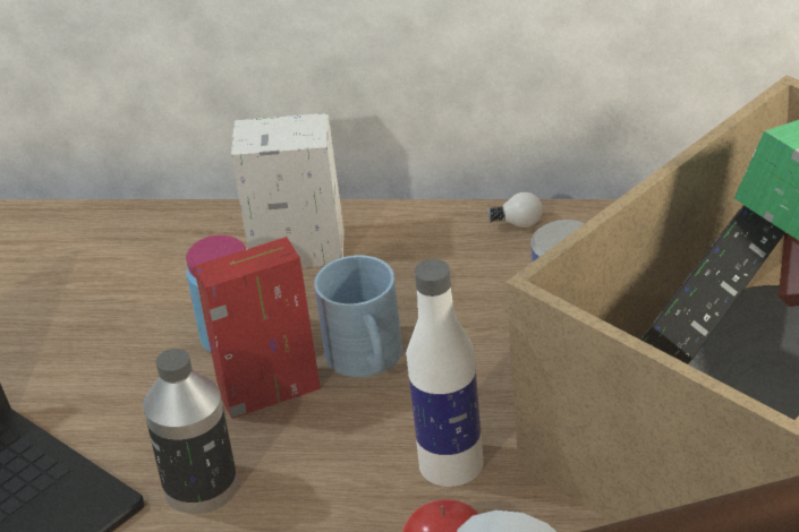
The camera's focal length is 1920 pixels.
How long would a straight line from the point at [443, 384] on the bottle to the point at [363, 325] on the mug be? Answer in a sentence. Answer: A straight line from the point at [443, 384] on the bottle to the point at [363, 325] on the mug would be 0.19m long.
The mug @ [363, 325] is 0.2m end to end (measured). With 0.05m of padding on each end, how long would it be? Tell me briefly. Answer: That would be 0.3m.
